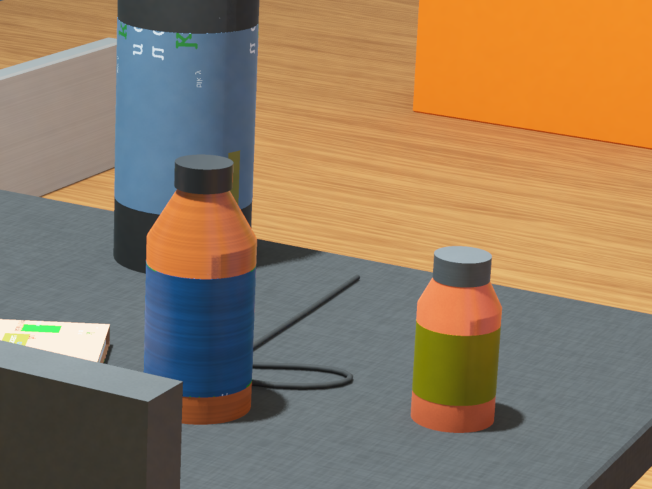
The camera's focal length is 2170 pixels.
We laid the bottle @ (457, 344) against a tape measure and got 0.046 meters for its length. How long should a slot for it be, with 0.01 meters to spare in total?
0.056 meters.
